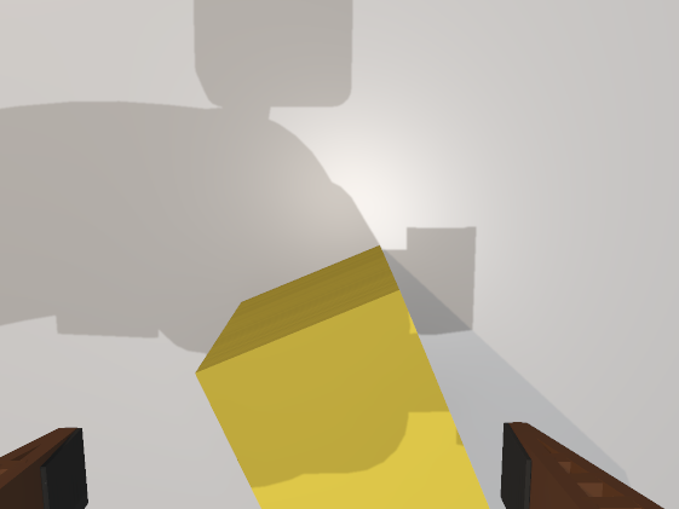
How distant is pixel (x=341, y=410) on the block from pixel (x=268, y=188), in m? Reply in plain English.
My estimate is 0.086 meters.
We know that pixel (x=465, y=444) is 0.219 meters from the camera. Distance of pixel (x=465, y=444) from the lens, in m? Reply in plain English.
From what you told me, 0.219 meters.
